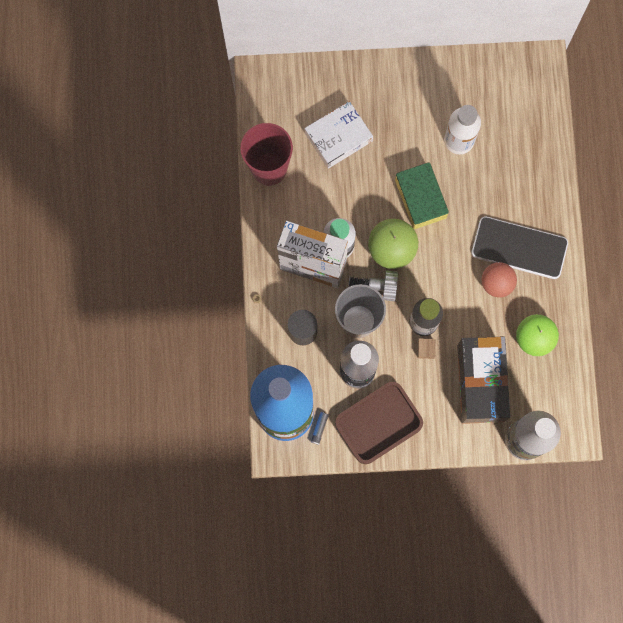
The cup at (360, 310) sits 2.1m from the camera.
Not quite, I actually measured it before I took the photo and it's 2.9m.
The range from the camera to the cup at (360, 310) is 2.9m.
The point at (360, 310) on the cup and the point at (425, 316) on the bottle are 0.2m apart.
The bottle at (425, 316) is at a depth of 2.7m.
